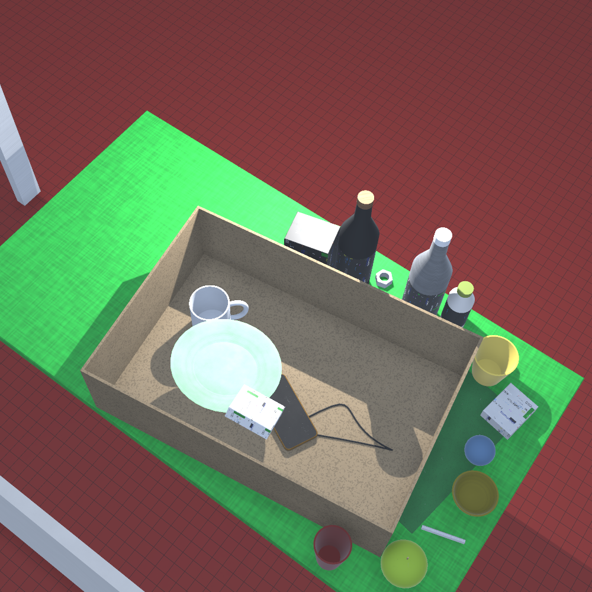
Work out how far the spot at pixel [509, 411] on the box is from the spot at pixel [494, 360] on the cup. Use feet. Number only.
0.4

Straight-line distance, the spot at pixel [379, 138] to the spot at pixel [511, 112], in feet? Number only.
1.6

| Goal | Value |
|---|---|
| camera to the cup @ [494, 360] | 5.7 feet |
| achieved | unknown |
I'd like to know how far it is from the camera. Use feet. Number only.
5.6

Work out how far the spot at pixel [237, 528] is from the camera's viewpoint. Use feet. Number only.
7.4

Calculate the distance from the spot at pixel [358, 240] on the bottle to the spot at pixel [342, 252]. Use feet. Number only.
0.2

